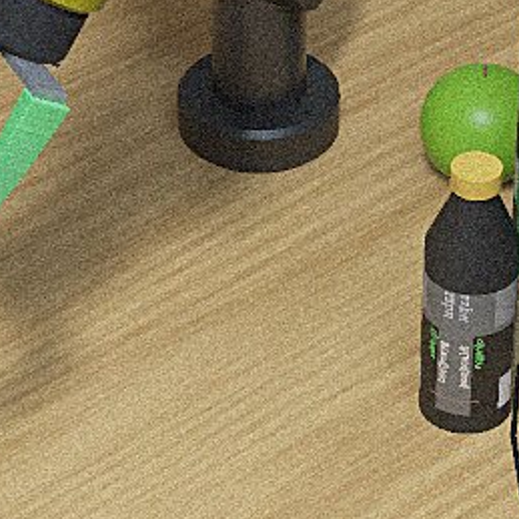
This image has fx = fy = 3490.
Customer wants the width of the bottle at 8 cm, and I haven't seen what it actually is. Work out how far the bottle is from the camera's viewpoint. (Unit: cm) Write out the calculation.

True size: about 5.5 cm
Endpoints: (424, 291), (518, 295)
Size in the image = sqrt((518 - 424)^2 + (295 - 291)^2) = 94 px
Distance = focal length * true size / size in the image = 3490 * 5.5 / 94 = 204.2 cm
